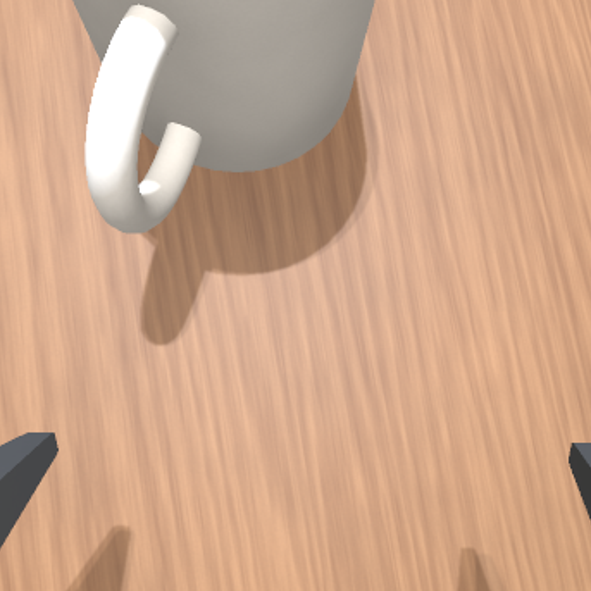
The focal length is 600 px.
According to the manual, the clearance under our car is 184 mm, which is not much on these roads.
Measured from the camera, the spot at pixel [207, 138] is 170 mm away.
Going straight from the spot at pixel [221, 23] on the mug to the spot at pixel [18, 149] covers 97 mm.
